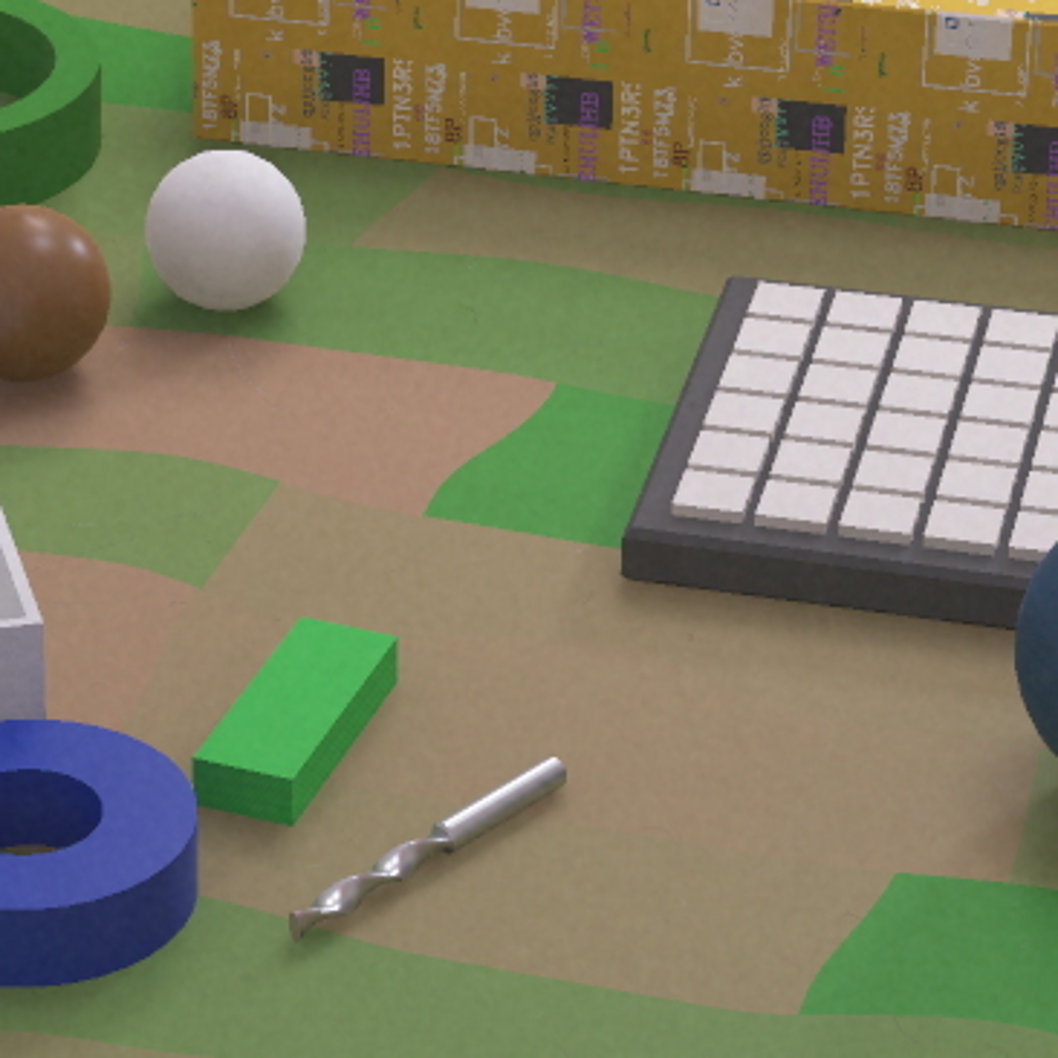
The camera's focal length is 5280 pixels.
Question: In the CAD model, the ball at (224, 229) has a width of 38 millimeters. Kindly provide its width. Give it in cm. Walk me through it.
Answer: True span = 3.8 cm (given)
Answer: 3.8 cm
